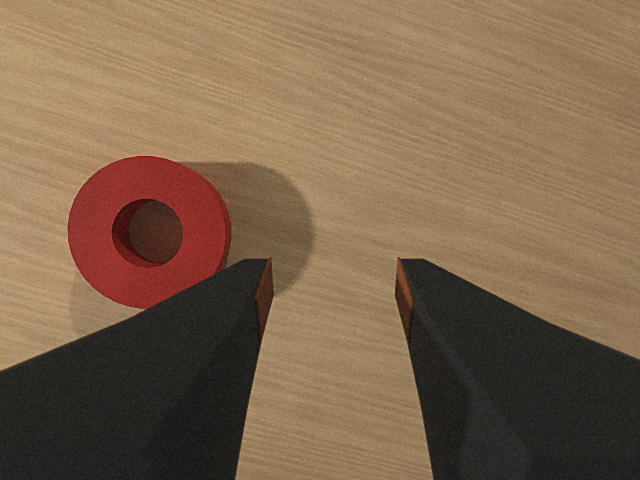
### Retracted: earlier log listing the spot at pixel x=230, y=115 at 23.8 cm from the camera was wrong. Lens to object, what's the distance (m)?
0.196 metres

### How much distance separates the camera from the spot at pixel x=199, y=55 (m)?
0.193 metres

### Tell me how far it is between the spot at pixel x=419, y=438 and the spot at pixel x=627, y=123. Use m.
0.207 metres

